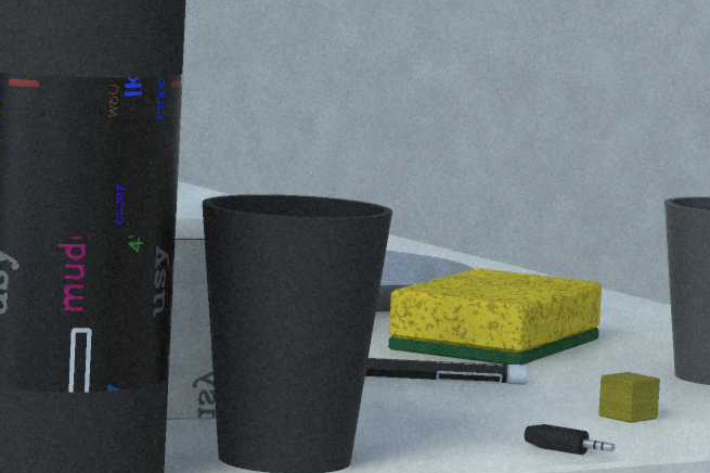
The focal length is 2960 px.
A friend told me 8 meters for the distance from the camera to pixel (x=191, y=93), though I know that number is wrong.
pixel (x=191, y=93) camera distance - 5.724 meters
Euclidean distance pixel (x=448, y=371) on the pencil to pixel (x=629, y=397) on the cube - 0.11 meters
